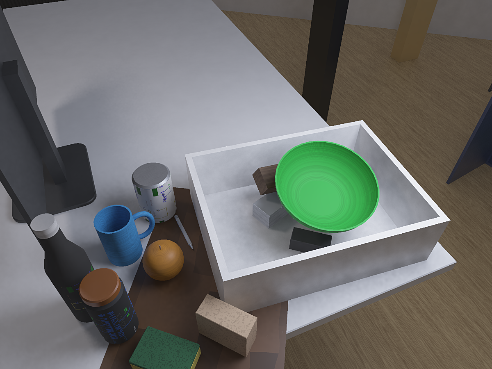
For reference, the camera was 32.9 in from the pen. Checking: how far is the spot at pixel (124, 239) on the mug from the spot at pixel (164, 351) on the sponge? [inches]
8.6 in
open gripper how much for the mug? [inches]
4 in
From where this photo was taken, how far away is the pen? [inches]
32.9 in
